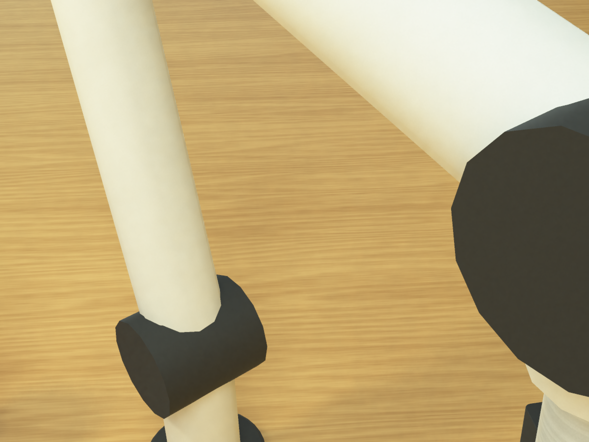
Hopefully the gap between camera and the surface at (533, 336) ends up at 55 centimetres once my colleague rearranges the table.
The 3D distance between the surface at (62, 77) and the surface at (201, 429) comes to 114 centimetres.
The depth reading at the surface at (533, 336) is 25 centimetres.
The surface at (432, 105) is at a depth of 27 centimetres.
